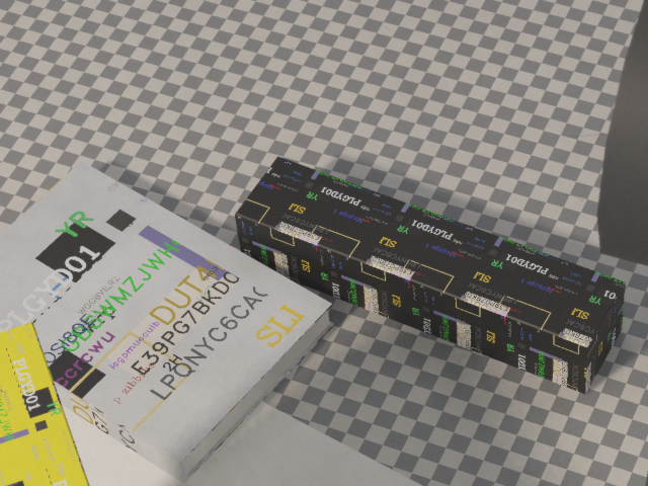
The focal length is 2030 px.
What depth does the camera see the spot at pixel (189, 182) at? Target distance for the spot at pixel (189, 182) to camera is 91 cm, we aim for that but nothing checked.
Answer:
I'd estimate 114 cm.
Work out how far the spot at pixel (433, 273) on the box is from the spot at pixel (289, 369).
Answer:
Straight line: 9 cm.
